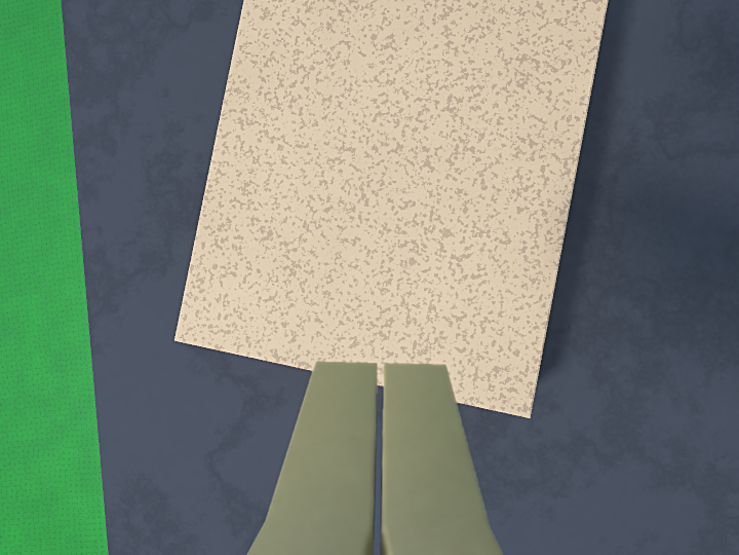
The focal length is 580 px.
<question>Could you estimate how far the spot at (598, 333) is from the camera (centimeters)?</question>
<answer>Around 30cm</answer>
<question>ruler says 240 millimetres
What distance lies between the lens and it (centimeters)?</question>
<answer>24cm</answer>
